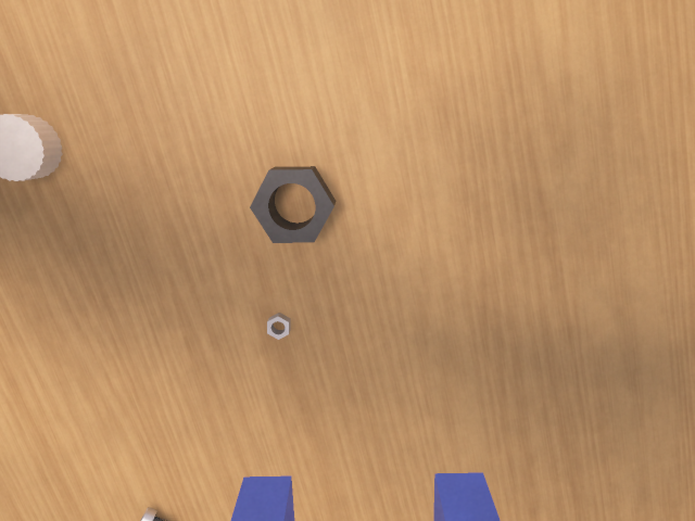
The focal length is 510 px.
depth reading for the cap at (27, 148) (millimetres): 264
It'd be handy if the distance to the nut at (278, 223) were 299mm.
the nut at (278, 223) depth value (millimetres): 272
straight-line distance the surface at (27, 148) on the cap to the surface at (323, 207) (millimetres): 157
